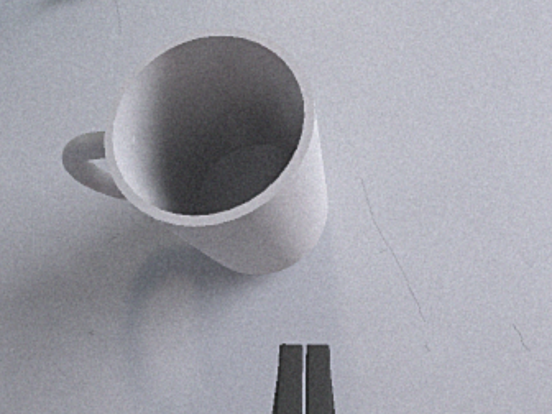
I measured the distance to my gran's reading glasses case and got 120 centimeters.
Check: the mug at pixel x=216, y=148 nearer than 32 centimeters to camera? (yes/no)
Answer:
Yes.
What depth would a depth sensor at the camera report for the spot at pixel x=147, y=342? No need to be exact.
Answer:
Approx. 23 centimeters.
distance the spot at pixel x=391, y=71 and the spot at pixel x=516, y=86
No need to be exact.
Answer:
Approx. 7 centimeters.
